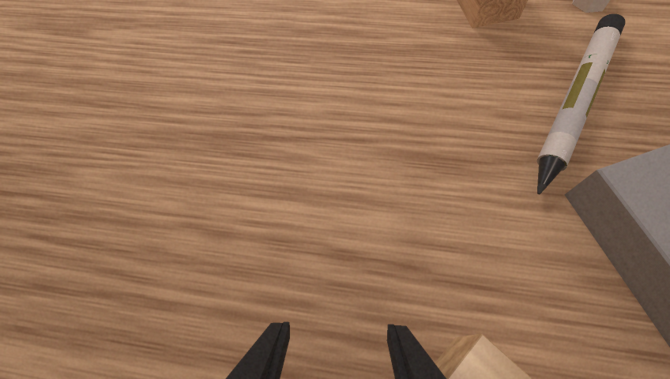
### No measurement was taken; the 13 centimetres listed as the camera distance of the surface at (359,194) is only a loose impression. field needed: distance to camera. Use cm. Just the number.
15.8

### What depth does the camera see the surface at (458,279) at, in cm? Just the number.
14

